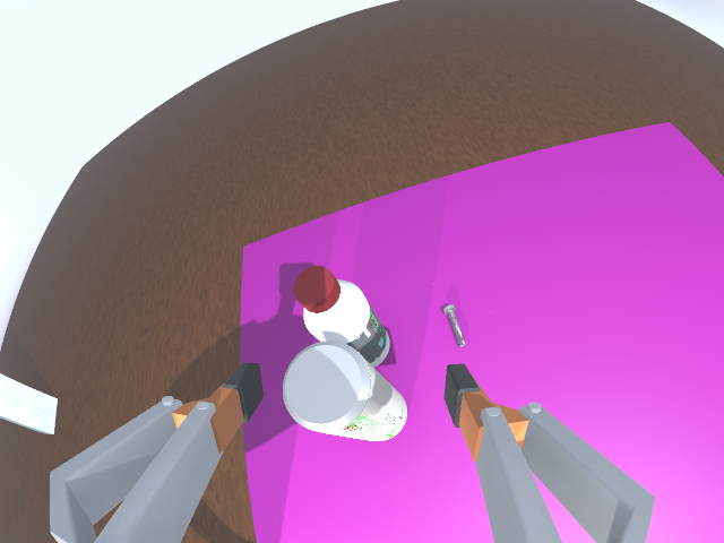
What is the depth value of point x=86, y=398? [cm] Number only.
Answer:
118.9
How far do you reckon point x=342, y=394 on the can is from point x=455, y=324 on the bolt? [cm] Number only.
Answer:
16.4
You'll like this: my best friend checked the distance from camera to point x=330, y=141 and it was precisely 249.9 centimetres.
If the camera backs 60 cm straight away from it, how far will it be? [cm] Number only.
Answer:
309.9
